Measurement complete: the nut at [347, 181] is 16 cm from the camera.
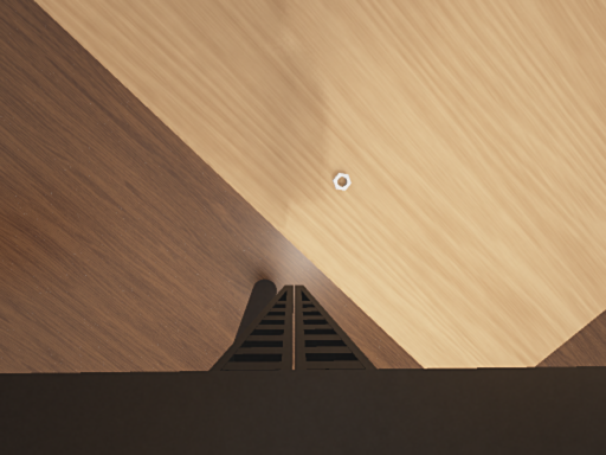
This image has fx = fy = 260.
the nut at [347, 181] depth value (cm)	16
